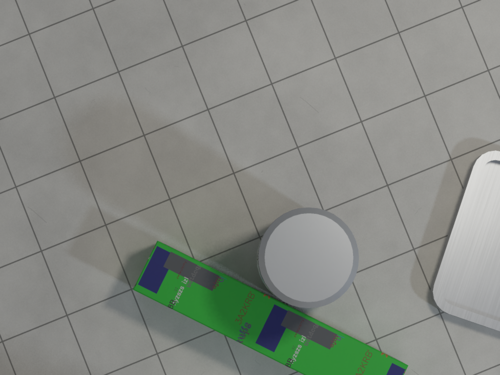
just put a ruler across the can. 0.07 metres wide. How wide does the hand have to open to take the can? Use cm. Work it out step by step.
Physical size ≈ 7.0 cm (your figure)
Answer: 7.0 cm
